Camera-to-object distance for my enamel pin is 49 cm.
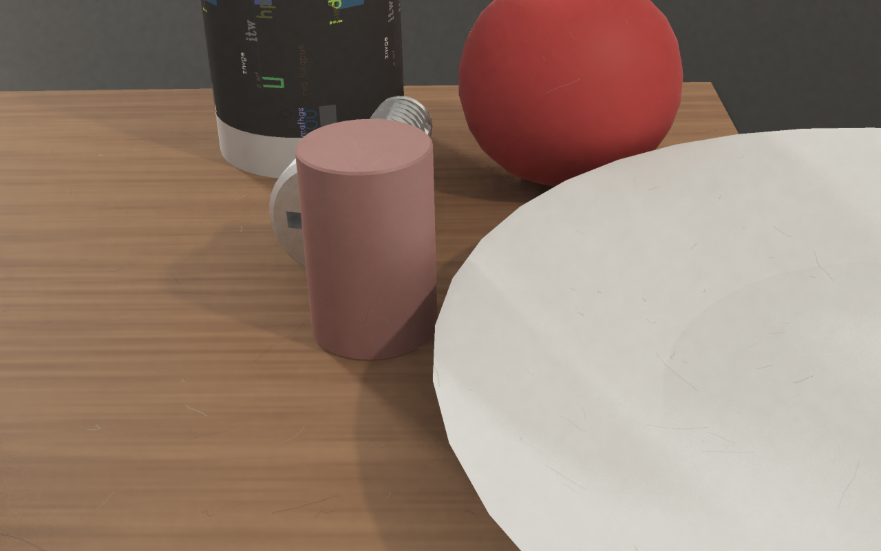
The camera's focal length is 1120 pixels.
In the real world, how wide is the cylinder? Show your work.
Distance from the camera ≈ 27.4 cm
Edge pixels: (303, 242), (435, 237)
Apparent span = √((435 − 303)² + (242 − 237)²) = 132 px
Real span = distance from the camera × apparent span / focal length = 27.4 × 132 / 1120 = 3.2 cm
